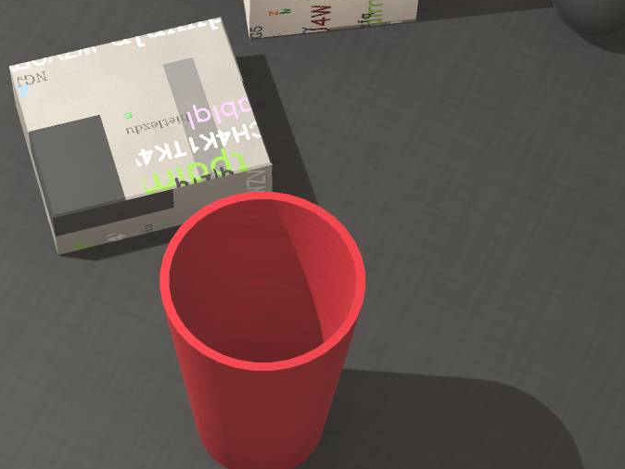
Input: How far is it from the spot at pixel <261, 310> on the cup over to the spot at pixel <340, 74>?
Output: Just about 142 millimetres.
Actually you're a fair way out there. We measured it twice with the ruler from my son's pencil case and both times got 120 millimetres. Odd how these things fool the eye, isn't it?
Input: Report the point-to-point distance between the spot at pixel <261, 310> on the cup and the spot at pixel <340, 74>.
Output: I get 120 millimetres.
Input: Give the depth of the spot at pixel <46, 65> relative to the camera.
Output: 694 millimetres from the camera.
